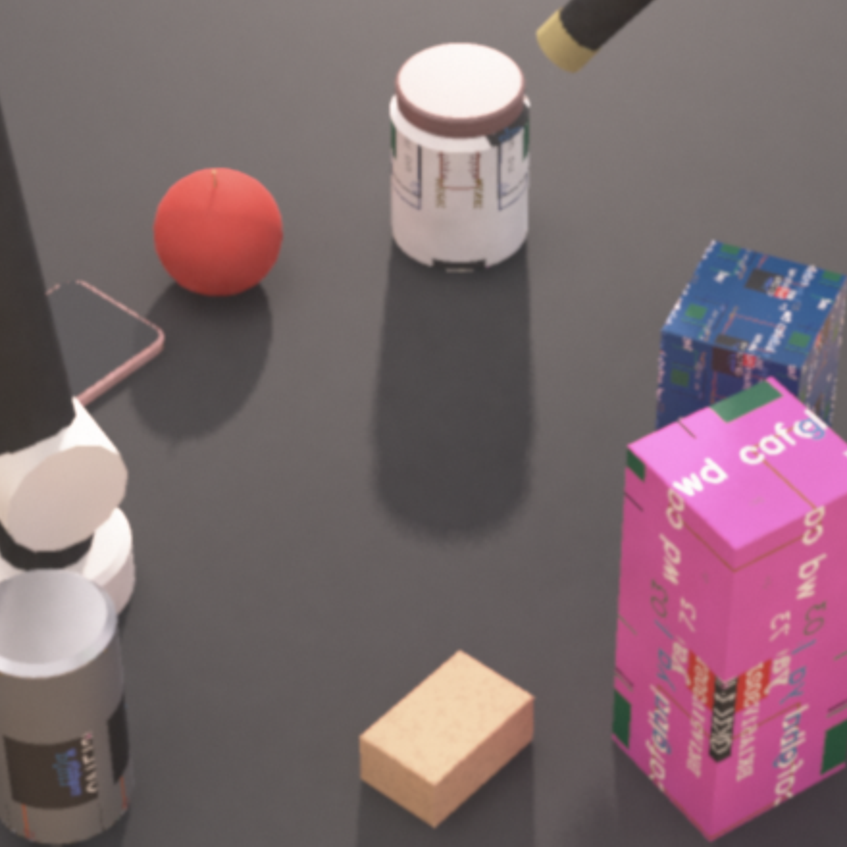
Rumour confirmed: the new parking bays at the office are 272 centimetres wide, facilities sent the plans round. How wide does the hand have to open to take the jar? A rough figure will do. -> 8 centimetres
